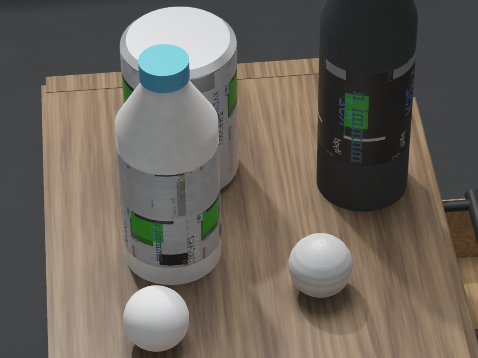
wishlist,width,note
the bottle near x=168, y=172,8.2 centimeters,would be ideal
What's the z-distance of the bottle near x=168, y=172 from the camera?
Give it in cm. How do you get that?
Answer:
Actual size ≈ 6.1 cm
Endpoints: (118, 166), (219, 162)
Apparent size = sqrt((219 - 118)^2 + (166 - 162)^2) = 101 px
Focal length ≈ 1910 px
Distance from the camera = focal length * actual size / apparent size = 1910 * 6.1 / 101 = 115.4 cm
